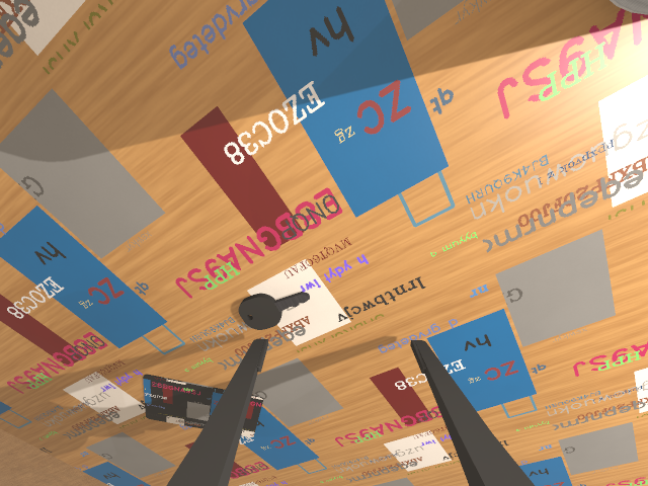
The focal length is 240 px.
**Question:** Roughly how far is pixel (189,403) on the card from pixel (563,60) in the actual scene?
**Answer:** Somewhere around 28.2 cm.

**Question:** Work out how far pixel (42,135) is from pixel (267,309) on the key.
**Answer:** About 12.9 cm, straight-line.

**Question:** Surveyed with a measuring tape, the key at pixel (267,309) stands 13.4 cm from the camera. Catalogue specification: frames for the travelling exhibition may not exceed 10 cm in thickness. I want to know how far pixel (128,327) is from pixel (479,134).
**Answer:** I get 21.2 cm.

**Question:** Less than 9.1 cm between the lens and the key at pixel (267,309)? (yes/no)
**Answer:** no

